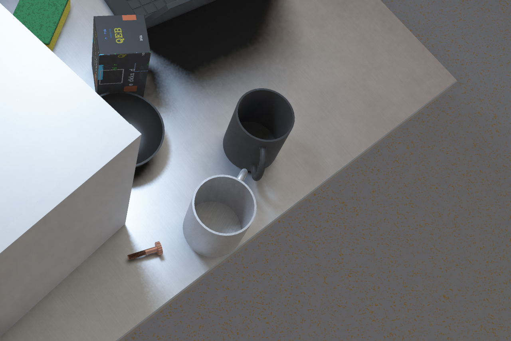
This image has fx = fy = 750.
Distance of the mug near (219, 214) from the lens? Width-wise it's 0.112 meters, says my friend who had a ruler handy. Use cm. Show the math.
True size ≈ 11.2 cm, as given
Edges: (182, 224), (256, 207)
Apparent size = sqrt((256 - 182)^2 + (224 - 207)^2) = 76 px
Depth = focal length * true size / apparent size = 750 * 11.2 / 76 = 110.5 cm
